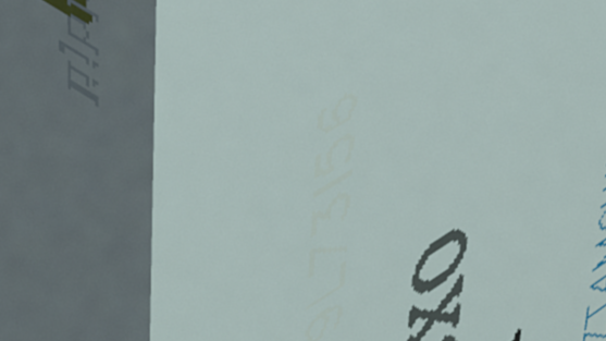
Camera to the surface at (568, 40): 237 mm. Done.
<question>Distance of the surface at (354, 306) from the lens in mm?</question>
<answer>It's 231 mm away.</answer>
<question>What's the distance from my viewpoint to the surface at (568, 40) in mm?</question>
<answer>The depth is 237 mm.</answer>
